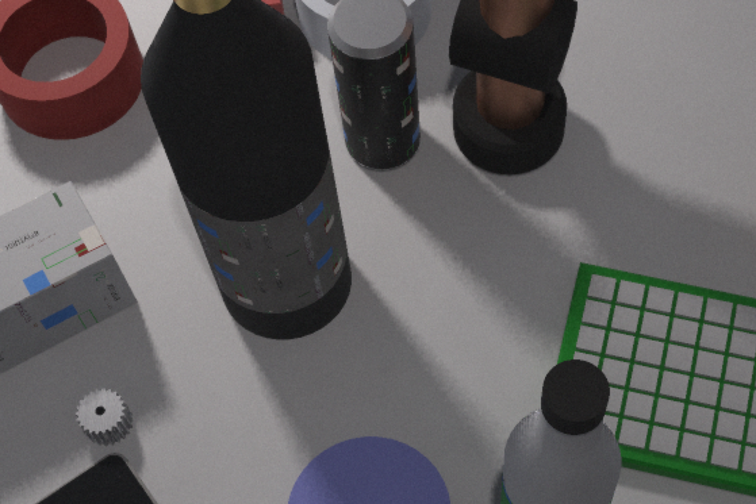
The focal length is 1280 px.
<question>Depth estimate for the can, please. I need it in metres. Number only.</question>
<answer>0.797</answer>
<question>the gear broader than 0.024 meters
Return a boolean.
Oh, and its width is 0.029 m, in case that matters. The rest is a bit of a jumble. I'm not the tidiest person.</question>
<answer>true</answer>
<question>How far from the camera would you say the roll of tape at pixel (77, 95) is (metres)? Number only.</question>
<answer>0.861</answer>
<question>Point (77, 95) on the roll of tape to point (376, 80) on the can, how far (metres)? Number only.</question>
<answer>0.218</answer>
